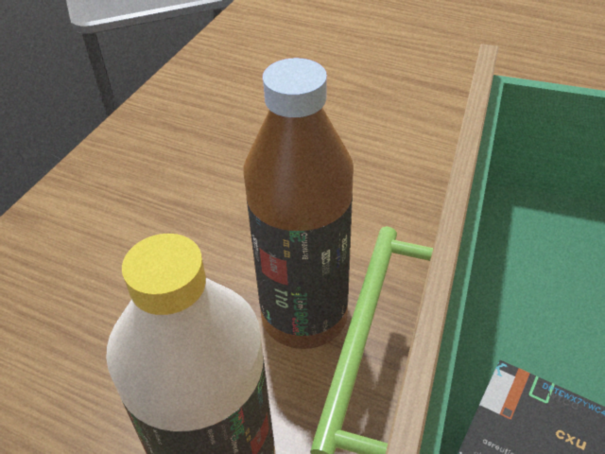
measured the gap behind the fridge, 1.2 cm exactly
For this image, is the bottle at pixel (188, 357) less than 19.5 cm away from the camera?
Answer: no
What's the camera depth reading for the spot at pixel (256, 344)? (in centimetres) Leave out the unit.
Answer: 27.9
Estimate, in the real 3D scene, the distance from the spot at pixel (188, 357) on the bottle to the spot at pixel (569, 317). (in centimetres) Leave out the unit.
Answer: 26.9
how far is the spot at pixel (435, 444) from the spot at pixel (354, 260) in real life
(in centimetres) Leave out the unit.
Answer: 21.6
